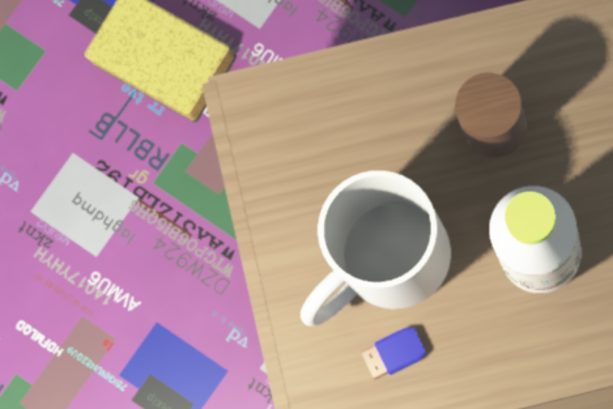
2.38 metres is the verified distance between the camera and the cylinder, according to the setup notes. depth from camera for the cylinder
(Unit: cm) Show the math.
Depth ≈ 238.0 cm (your figure)
Answer: 238.0 cm
